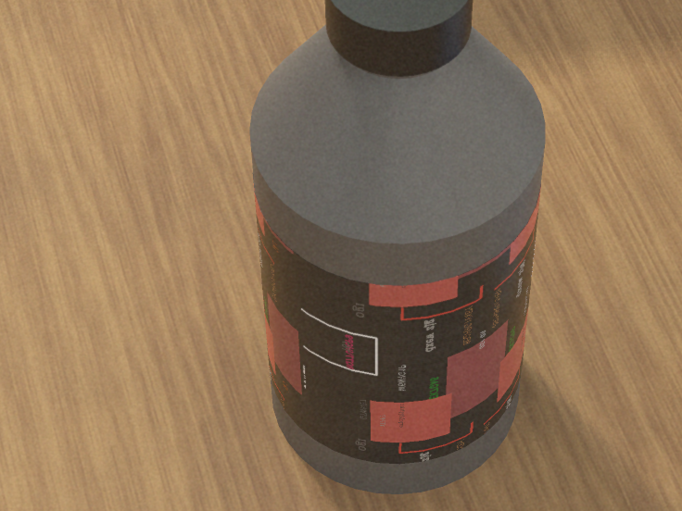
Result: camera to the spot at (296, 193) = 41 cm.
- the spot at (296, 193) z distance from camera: 41 cm.
